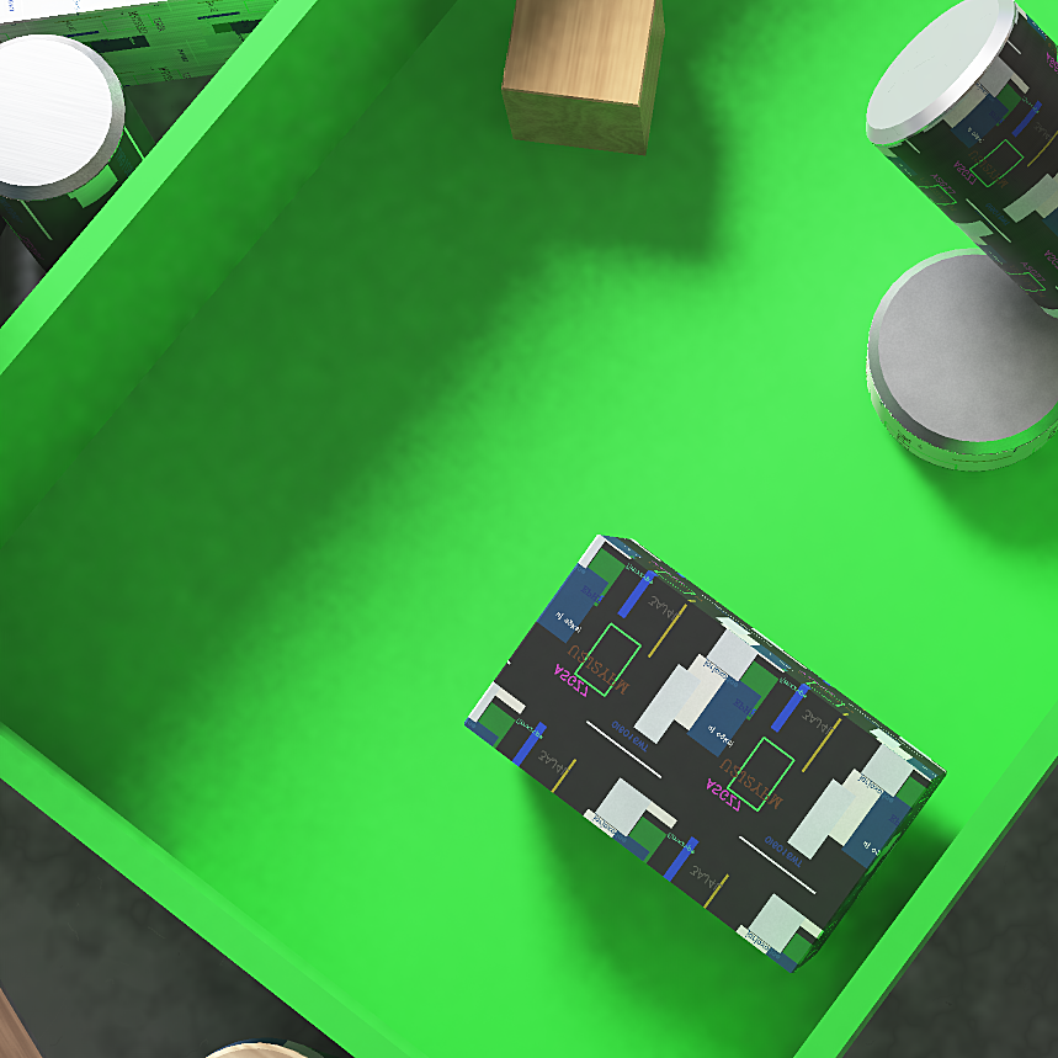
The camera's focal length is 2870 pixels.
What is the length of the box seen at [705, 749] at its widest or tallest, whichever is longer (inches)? Roughly 6.1 inches
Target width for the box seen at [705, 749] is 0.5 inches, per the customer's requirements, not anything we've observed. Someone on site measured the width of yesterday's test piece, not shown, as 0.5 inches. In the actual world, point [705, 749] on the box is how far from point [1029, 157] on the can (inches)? Roughly 9.7 inches
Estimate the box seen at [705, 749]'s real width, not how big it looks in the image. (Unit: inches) Roughly 3.7 inches
